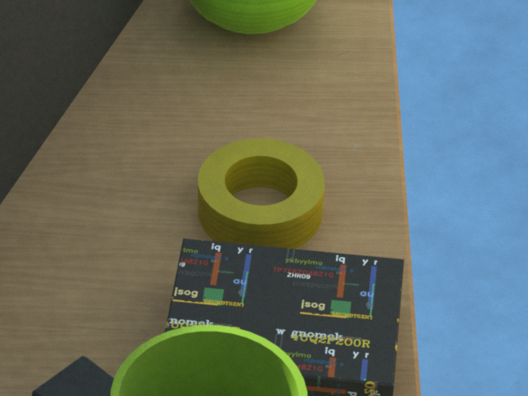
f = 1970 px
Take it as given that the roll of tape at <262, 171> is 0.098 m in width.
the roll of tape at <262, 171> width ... 0.098 m.
